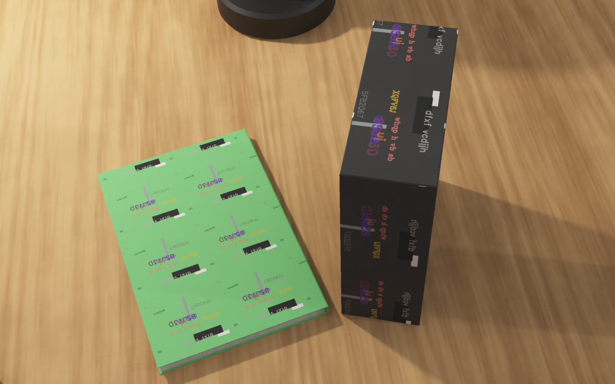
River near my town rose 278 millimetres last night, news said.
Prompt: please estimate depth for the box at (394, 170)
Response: 582 millimetres

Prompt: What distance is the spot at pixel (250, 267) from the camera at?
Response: 746 millimetres

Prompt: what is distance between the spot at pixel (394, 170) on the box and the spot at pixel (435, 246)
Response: 202 millimetres

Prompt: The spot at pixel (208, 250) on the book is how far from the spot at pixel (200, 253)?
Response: 8 millimetres

